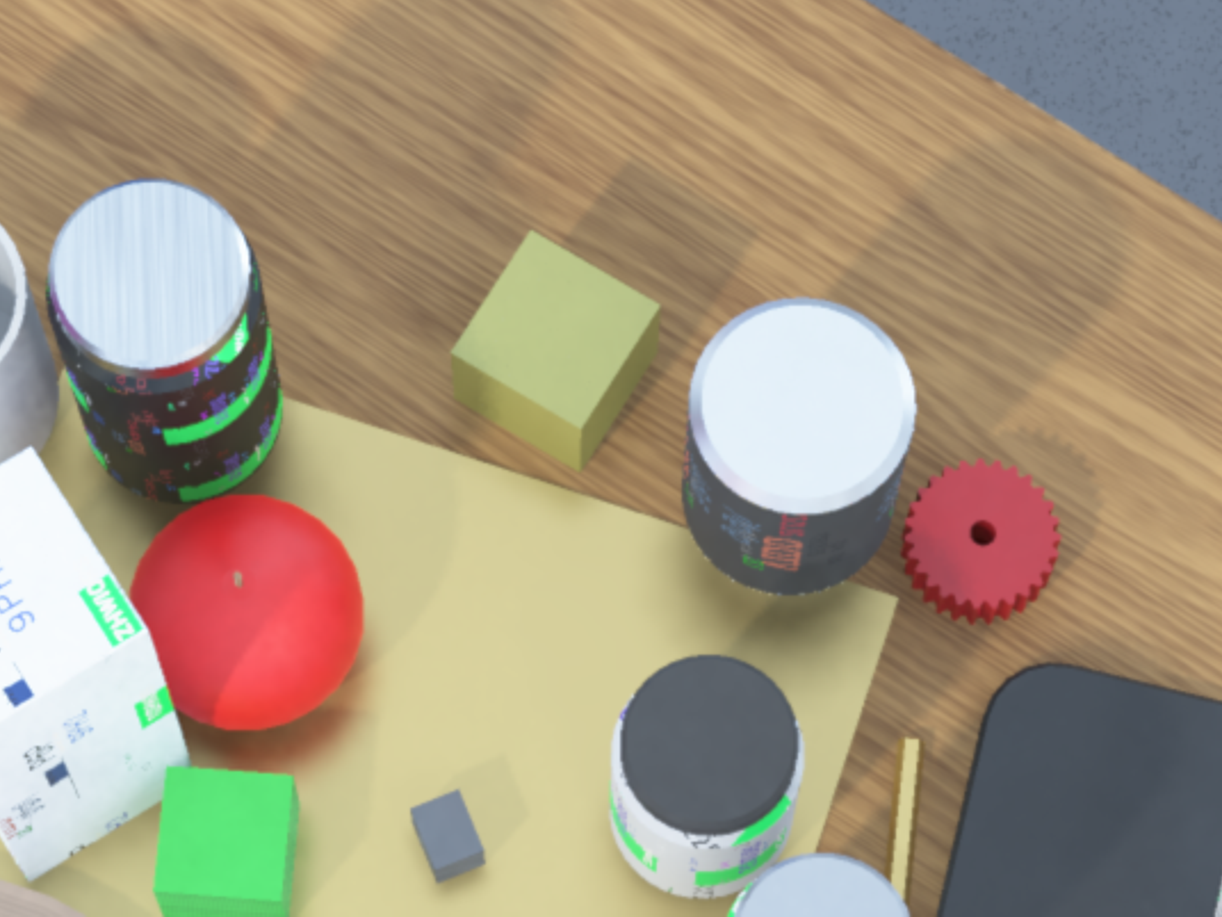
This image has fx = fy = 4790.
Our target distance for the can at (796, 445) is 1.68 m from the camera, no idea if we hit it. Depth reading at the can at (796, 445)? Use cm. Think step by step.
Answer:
Actual size ≈ 7.1 cm
Opposite edges: (688, 437), (906, 456)
Size in pixels = √((906 - 688)² + (456 - 437)²) = 219 px
Distance = focal length · actual size / size in pixels = 4790 · 7.1 / 219 = 155.3 cm
